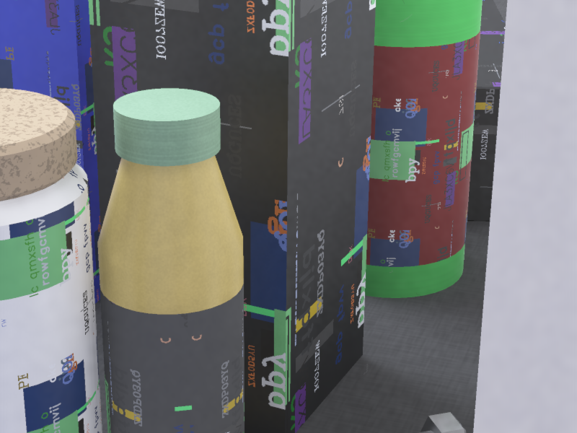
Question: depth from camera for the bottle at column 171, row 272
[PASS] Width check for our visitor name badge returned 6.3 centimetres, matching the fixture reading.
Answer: 35 centimetres

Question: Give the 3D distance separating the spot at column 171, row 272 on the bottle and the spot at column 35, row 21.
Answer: 18.3 centimetres

